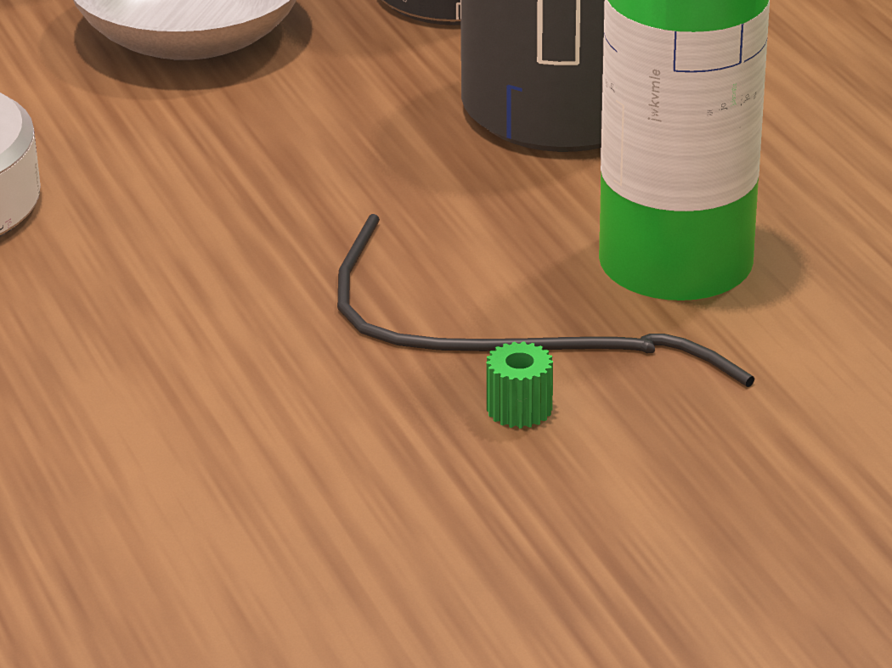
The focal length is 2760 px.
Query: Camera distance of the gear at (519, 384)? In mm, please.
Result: 965 mm
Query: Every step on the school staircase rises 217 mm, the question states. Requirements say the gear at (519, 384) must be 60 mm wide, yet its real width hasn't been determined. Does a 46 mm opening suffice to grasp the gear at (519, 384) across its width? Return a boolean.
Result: true
